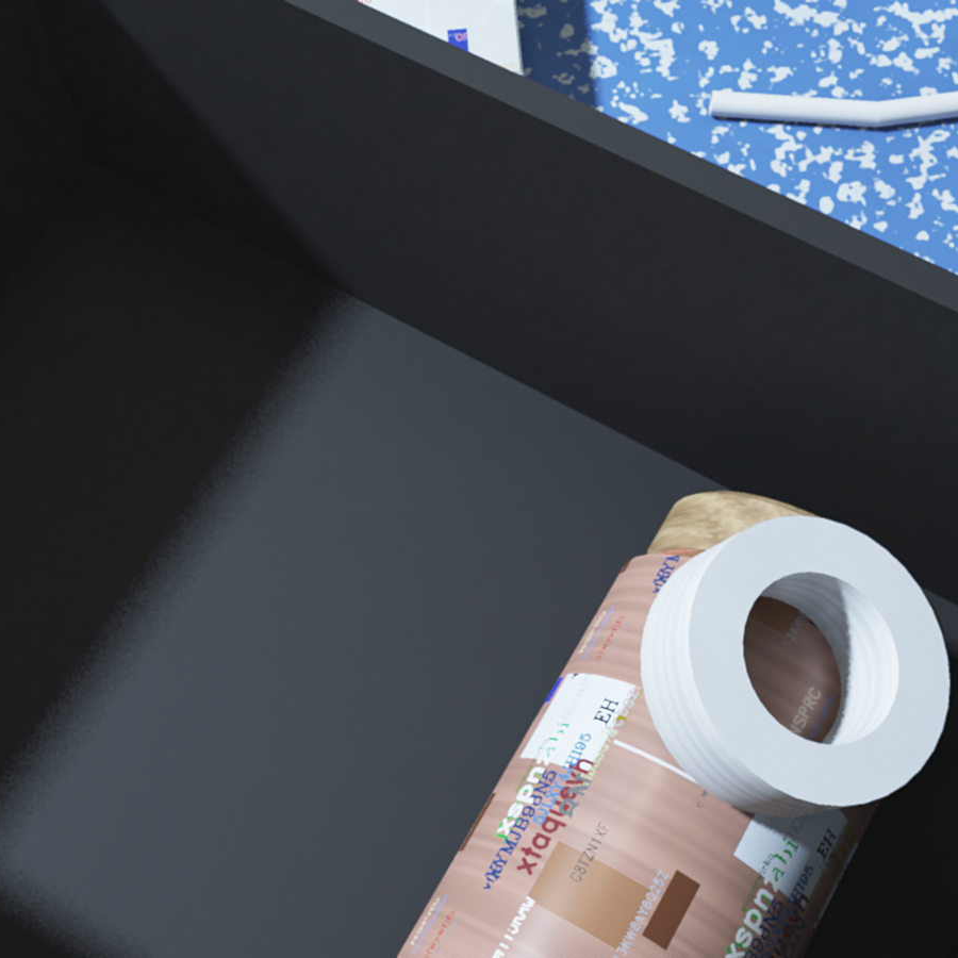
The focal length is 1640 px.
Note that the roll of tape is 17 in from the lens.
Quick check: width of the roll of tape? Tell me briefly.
3 in wide.
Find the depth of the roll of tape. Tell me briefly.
No need to estimate: it's 17 in.
